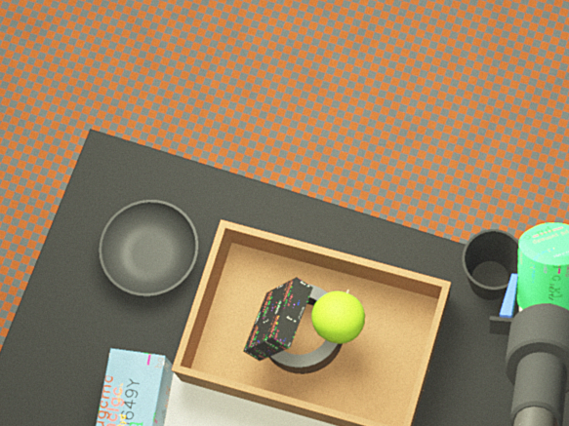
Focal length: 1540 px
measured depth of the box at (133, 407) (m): 1.89
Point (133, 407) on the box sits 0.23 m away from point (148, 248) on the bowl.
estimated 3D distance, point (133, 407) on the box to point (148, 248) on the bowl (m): 0.23
